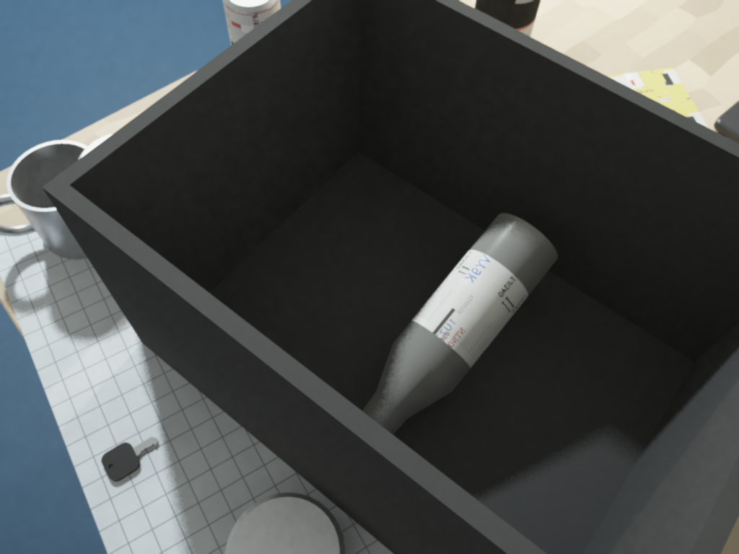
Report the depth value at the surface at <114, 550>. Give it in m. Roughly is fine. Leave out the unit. 0.5
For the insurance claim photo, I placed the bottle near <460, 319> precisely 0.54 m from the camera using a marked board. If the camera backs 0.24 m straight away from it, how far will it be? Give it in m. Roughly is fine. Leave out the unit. 0.78
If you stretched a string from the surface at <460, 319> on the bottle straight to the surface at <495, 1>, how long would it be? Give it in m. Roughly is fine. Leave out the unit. 0.41
